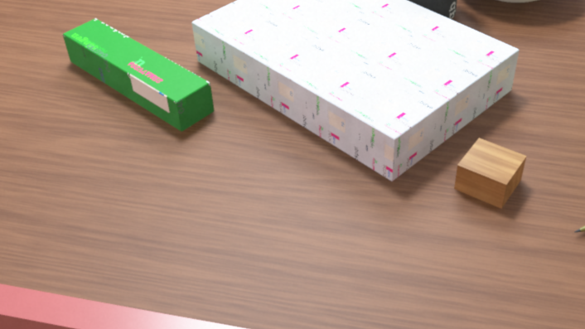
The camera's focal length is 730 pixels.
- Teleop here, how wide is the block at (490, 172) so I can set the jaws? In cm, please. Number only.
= 5.1
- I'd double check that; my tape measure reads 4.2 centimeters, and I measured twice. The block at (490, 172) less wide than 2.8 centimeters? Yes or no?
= No
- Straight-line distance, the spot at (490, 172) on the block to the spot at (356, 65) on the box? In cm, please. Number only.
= 14.3
